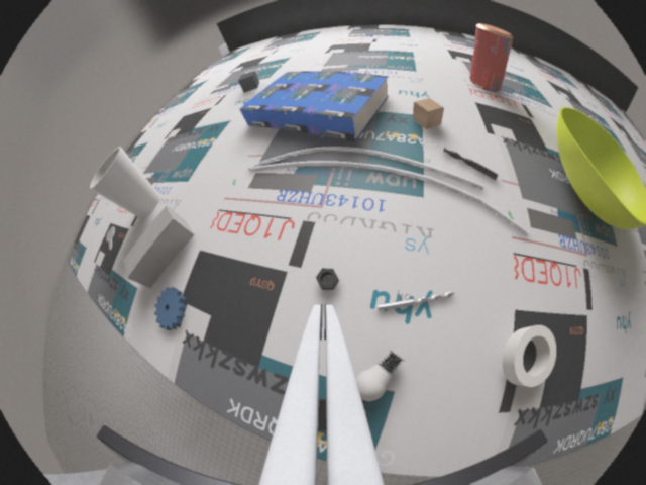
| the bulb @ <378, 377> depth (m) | 0.13 |
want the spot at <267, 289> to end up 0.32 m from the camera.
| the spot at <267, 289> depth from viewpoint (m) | 0.19 |
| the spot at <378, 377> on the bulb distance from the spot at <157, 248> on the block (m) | 0.25 |
